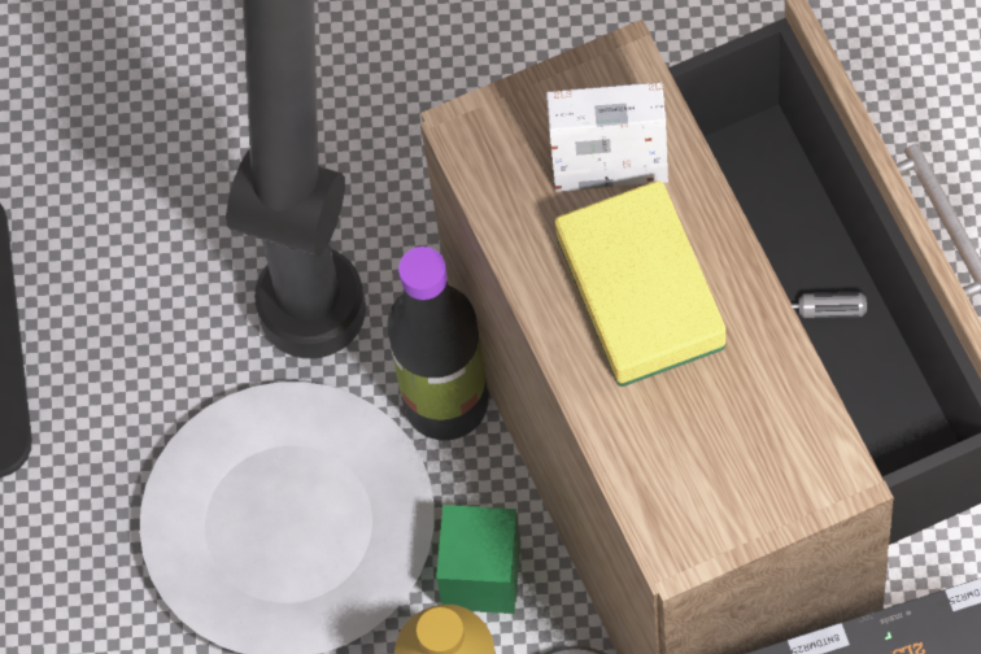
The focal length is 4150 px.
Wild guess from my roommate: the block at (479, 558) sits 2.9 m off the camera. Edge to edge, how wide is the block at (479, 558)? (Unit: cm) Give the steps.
Distance from the camera ≈ 279.1 cm
Opposite edges: (439, 555), (518, 562)
Apparent size = √((518 - 439)² + (562 - 555)²) = 79 px
Real size = distance from the camera × apparent size / focal length = 279.1 × 79 / 4150 = 5.3 cm
